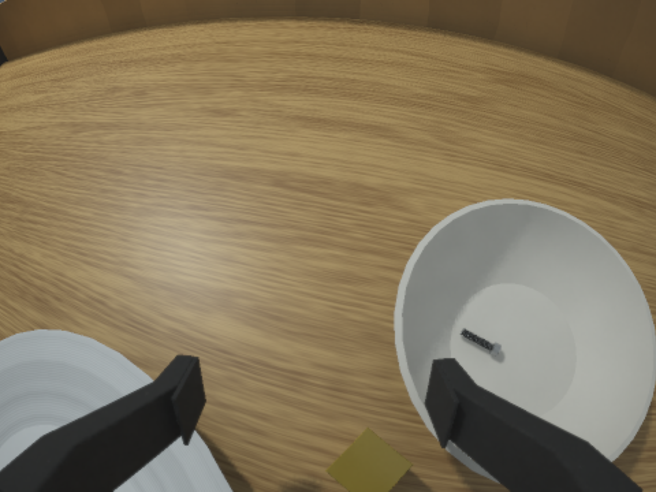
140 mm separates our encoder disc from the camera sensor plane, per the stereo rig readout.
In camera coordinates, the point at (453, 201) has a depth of 209 mm.
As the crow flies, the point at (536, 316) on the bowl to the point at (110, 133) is 351 mm.
